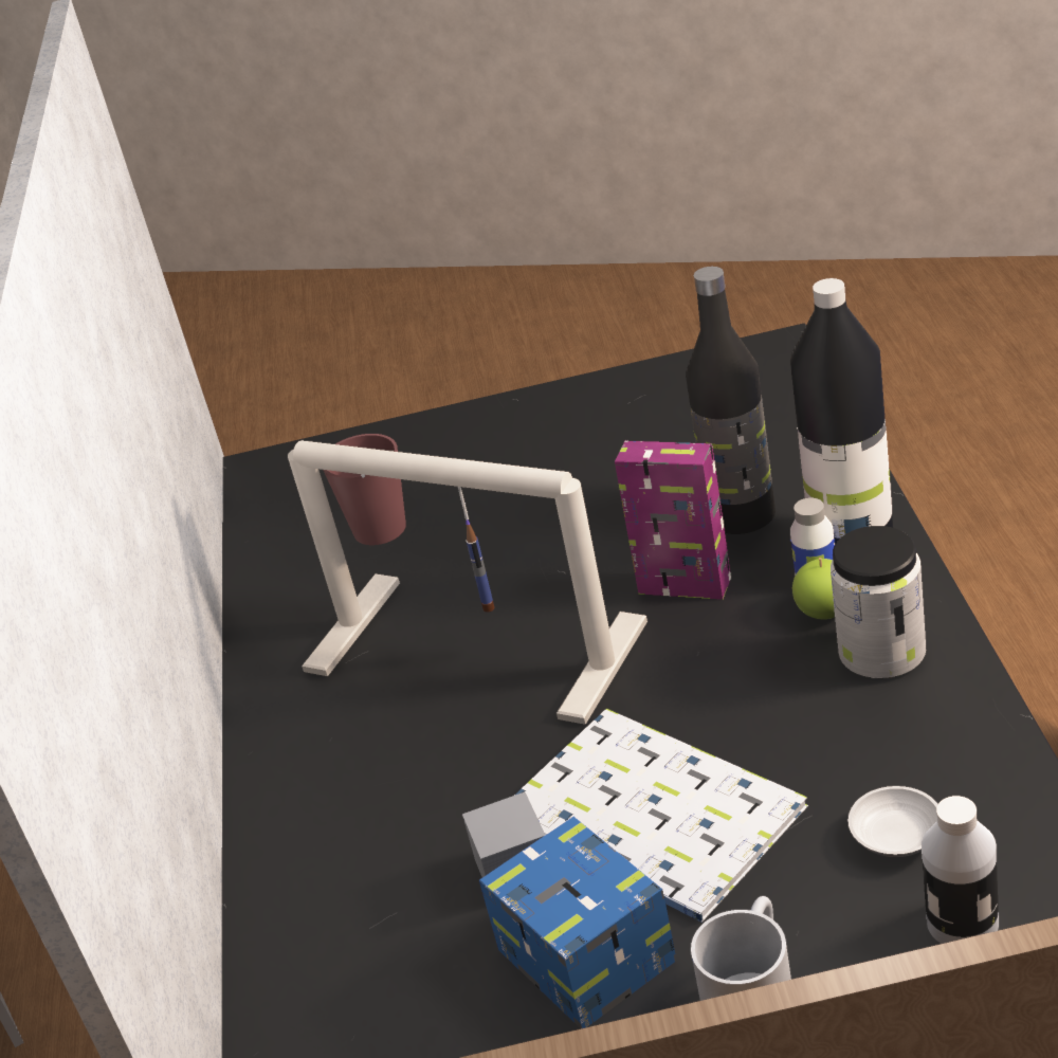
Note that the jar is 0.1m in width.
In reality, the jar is 0.1m wide.
